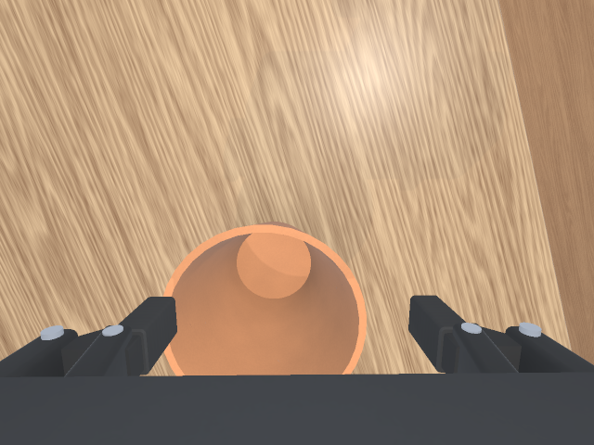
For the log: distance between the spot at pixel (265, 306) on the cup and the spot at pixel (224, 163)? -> 9.9 centimeters
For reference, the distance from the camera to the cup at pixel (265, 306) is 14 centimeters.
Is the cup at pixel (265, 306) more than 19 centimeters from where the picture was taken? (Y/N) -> N
